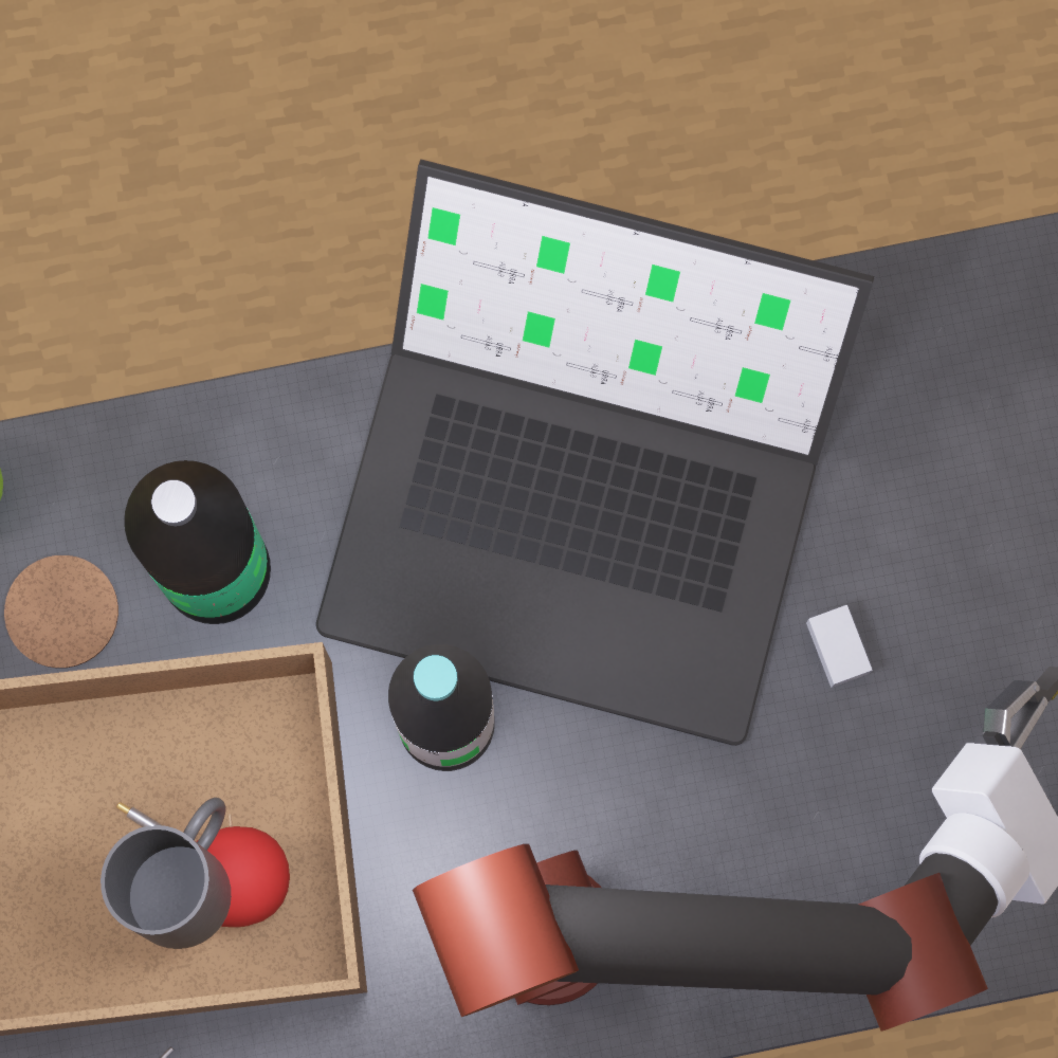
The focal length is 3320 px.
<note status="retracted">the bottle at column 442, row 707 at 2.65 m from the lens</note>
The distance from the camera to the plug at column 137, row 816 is 2.59 m.
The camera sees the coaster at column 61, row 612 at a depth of 2.62 m.
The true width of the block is 0.03 m.
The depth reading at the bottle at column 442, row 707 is 2.37 m.
